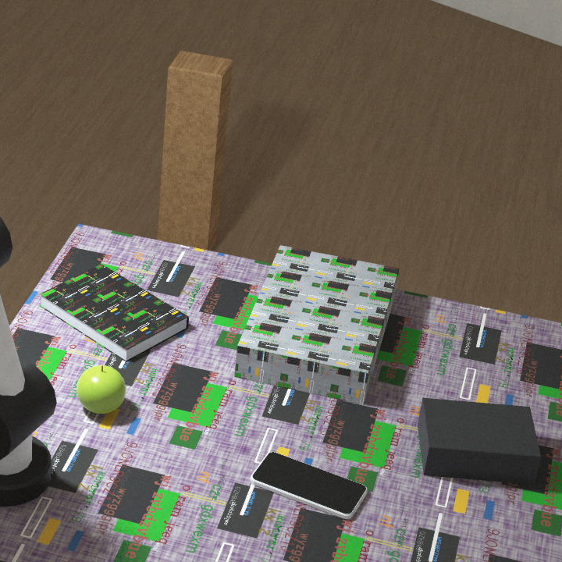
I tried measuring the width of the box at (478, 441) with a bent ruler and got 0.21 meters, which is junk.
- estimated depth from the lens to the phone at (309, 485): 2 meters.
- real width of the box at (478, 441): 0.15 meters.
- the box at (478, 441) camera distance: 2.02 meters.
